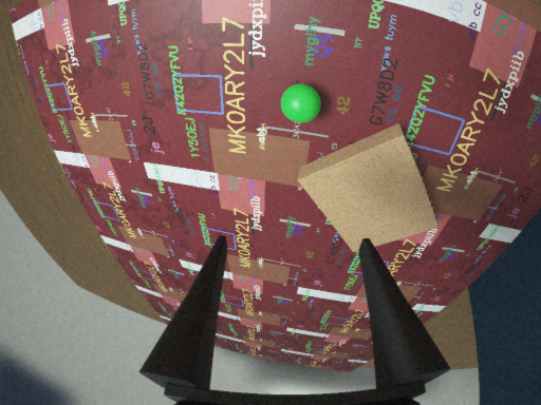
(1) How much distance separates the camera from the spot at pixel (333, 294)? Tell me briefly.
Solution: Depth: 588 millimeters.
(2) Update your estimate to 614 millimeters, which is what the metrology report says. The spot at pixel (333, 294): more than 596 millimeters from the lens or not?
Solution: Yes.
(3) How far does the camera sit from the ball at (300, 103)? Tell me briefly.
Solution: 267 millimeters from the camera.
